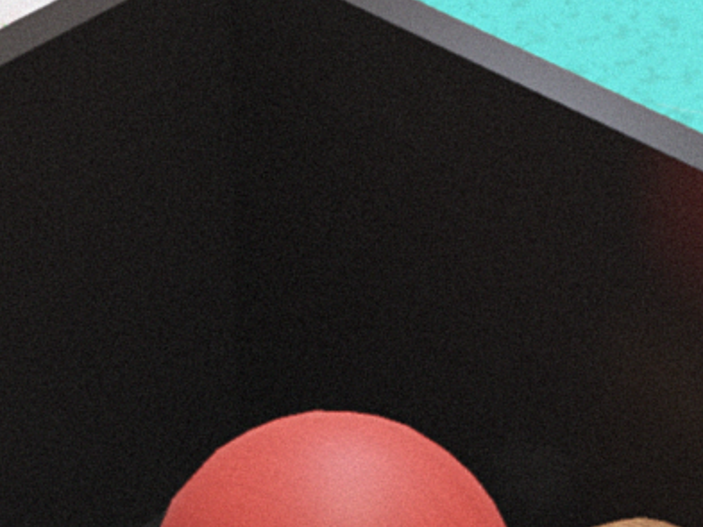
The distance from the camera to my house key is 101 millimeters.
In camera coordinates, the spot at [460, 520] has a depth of 497 millimeters.
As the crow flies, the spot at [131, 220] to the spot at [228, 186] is 35 millimeters.
